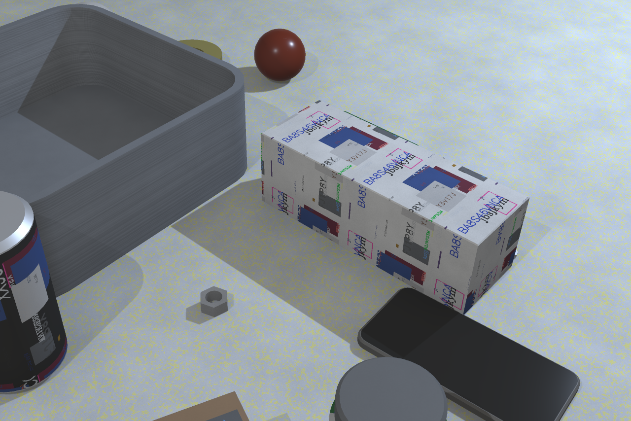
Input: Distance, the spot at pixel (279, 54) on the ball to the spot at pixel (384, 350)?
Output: 379 millimetres
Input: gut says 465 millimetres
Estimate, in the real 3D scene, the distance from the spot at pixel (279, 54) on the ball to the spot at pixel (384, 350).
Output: 379 millimetres
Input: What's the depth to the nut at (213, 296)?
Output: 561 millimetres
